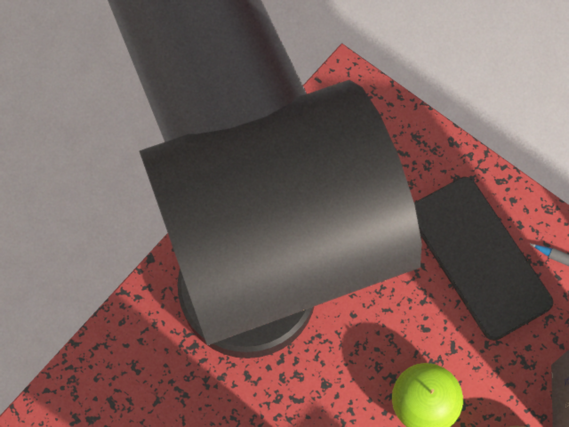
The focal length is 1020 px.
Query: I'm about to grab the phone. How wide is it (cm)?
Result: 7.5 cm
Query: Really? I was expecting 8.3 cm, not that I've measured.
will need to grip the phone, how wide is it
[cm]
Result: 7.5 cm
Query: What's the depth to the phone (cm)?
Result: 97.5 cm
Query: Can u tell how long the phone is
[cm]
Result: 15.5 cm
